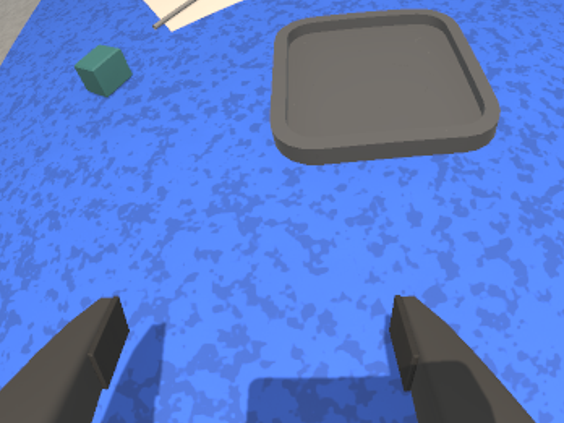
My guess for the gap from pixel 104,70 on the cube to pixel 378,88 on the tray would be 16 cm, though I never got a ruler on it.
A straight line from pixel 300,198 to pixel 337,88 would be 7.6 cm long.
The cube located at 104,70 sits 26.8 cm from the camera.
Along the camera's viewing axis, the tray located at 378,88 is 23.2 cm out.
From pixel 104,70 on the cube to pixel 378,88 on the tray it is 17.6 cm.
